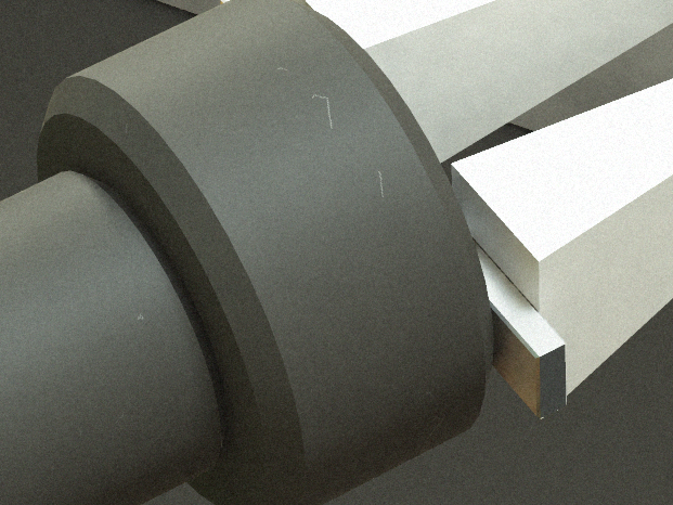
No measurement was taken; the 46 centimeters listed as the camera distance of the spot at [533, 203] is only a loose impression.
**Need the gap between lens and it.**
96.5 centimeters.

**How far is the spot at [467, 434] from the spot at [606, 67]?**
17.6 centimeters.

